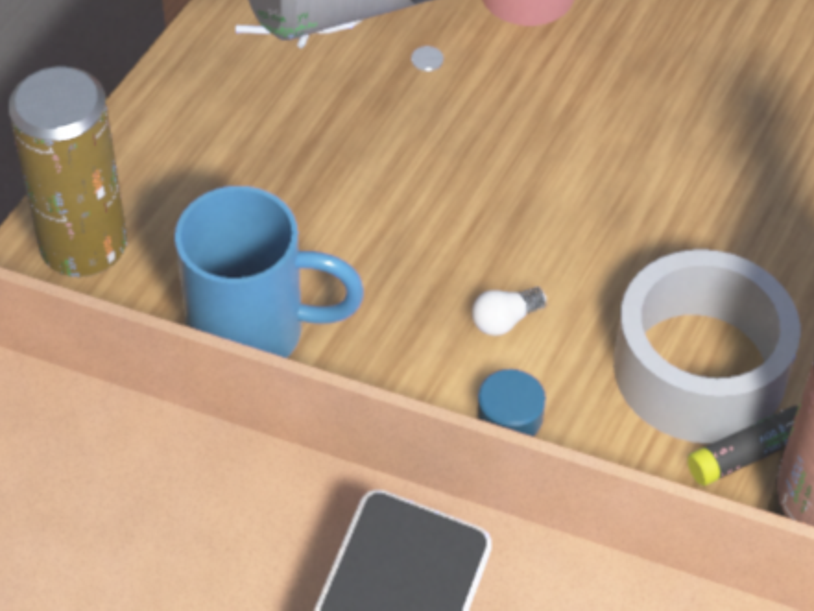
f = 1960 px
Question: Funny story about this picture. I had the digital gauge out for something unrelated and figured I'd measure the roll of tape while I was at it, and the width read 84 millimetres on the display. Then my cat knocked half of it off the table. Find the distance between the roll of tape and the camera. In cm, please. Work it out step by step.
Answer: Physical size: about 8.4 cm (as stated)
Edges: (619, 329), (793, 364)
Apparent size = sqrt((793 - 619)^2 + (364 - 329)^2) = 177 px
Distance from the camera = focal length * physical size / apparent size = 1960 * 8.4 / 177 = 93.0 cm
